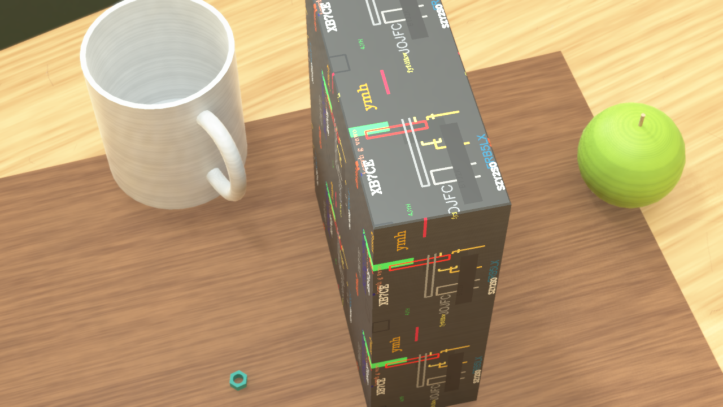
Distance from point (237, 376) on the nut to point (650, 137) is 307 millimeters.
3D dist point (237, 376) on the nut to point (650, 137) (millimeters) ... 307
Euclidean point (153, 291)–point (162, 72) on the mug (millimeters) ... 162
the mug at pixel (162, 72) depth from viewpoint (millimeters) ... 883
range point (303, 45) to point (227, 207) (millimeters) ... 157
